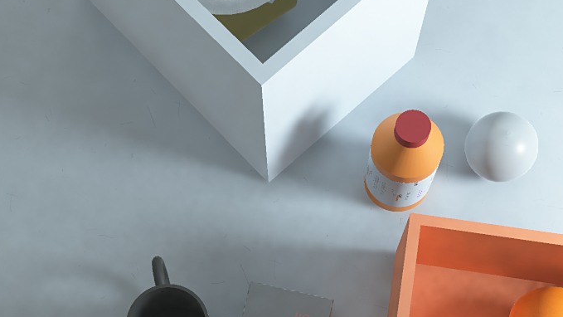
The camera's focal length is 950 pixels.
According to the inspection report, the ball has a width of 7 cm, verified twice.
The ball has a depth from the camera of 95 cm.
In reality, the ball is 7 cm wide.
